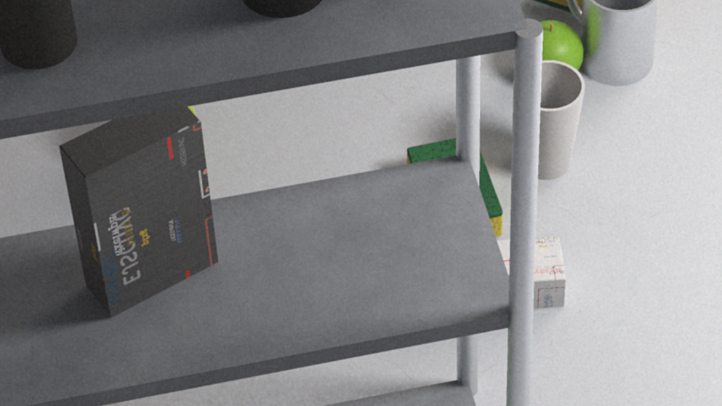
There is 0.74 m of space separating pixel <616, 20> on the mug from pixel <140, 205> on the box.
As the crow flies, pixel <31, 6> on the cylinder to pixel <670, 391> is 0.85 m.
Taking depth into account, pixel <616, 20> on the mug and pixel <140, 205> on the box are 0.74 m apart.
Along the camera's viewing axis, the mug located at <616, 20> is 2.29 m out.
